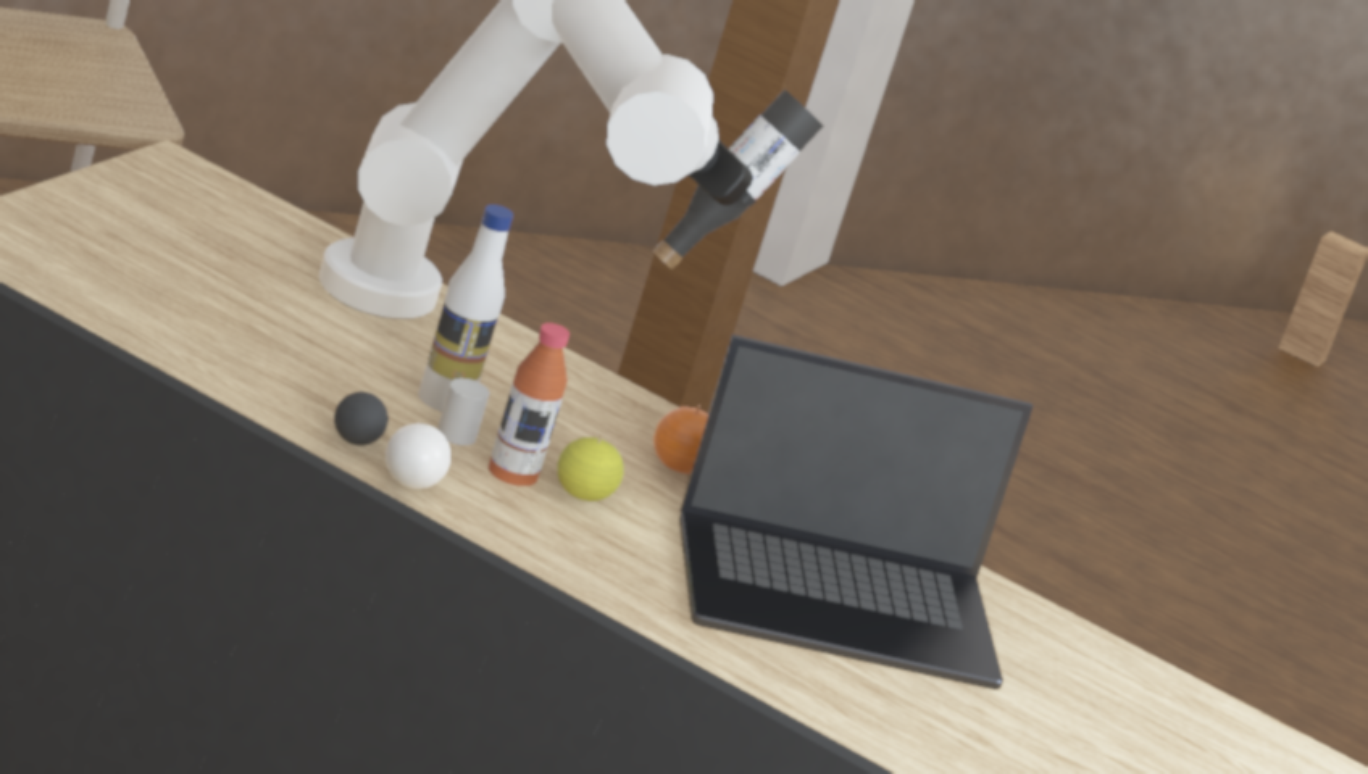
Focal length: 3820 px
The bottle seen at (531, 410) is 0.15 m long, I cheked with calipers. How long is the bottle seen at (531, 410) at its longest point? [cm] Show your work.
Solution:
Physical span: about 15.0 cm (from the question)
Answer: 15.0 cm
